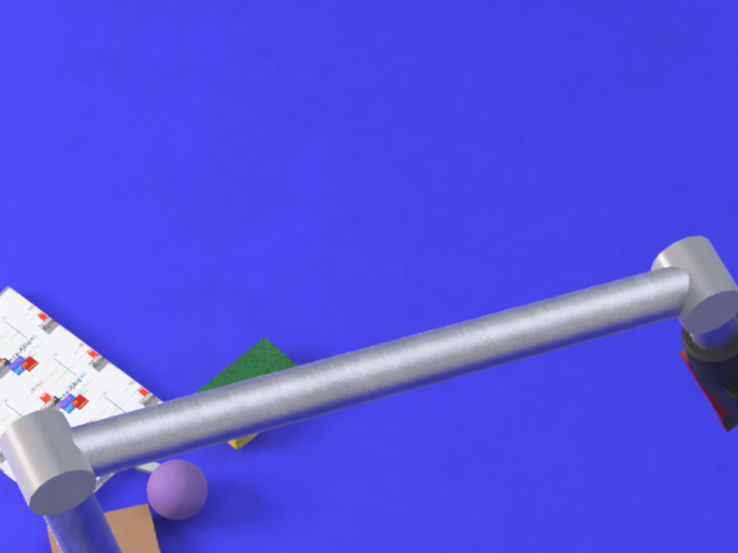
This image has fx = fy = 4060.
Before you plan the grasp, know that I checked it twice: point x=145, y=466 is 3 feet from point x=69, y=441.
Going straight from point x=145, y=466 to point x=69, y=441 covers 3 feet.
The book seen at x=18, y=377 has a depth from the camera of 13 feet.
